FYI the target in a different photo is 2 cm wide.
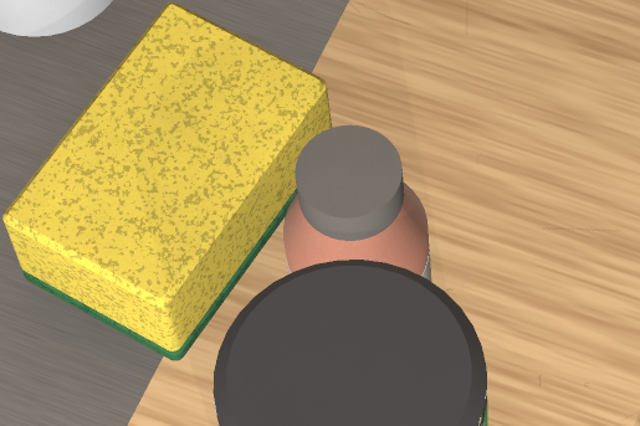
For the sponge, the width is 7 cm.
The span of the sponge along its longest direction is 10 cm.
